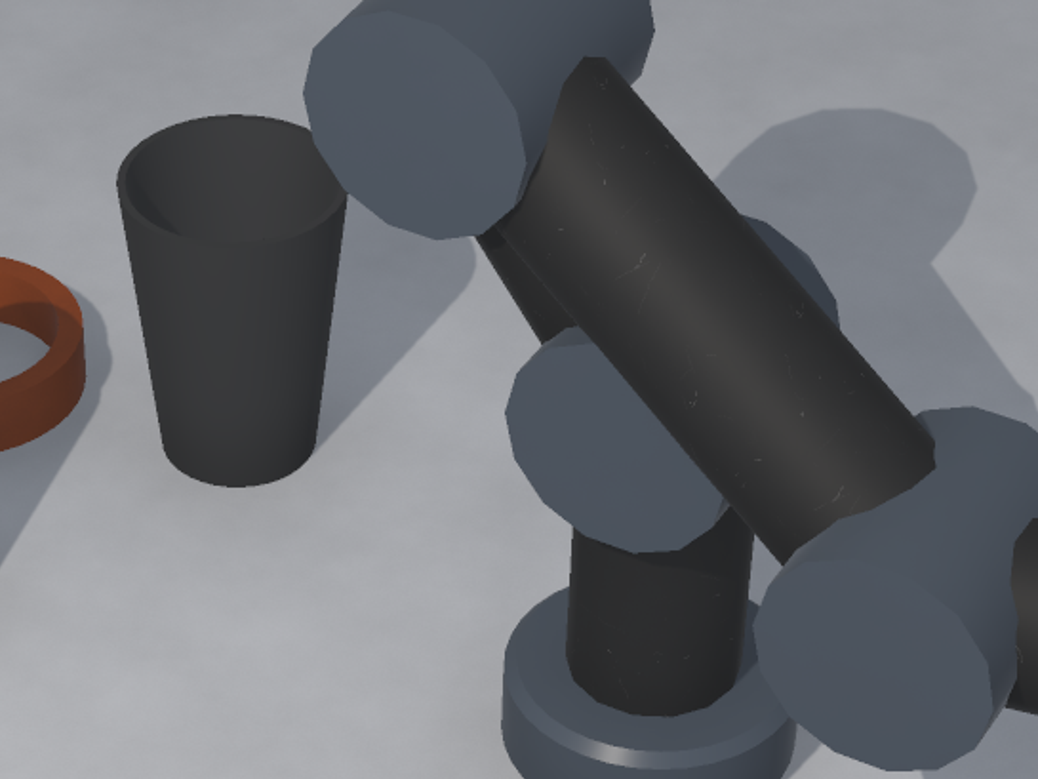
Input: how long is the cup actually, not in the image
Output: 0.13 m.
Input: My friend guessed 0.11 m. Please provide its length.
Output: 0.13 m.
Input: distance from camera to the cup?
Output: 1.29 m.
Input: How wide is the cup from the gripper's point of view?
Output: 0.07 m.
